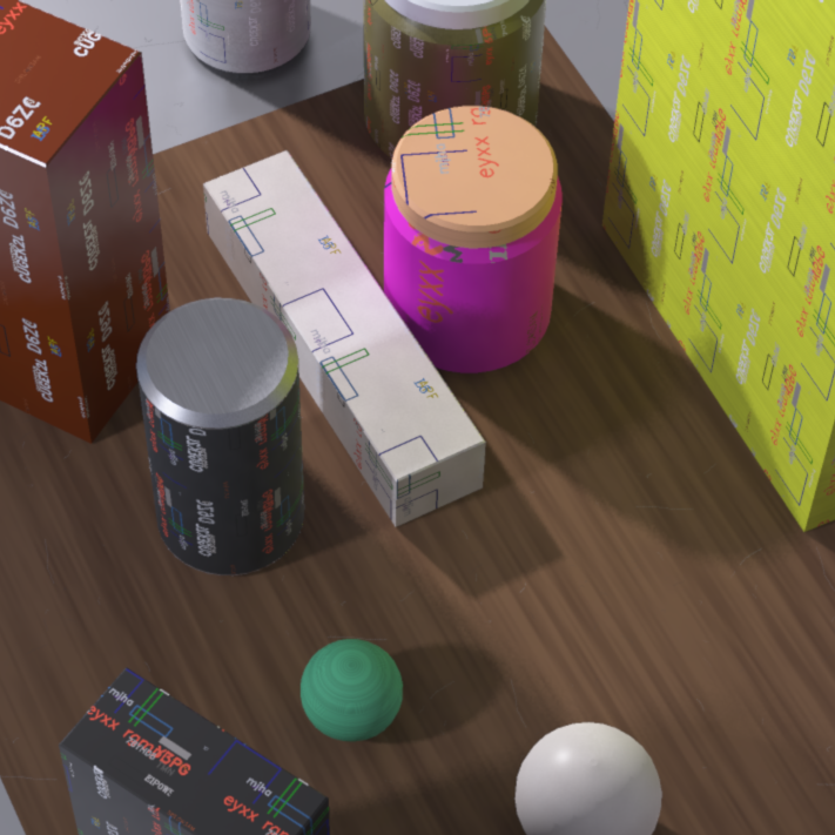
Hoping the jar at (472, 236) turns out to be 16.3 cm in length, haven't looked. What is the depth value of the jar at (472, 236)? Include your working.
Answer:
Physical size ≈ 12.3 cm
Opposite edges: (473, 106), (473, 371)
Apparent size = 371 - 106 = 265 px
Focal length ≈ 2460 px
Distance from the camera = focal length * physical size / apparent size = 2460 * 12.3 / 265 = 114.2 cm
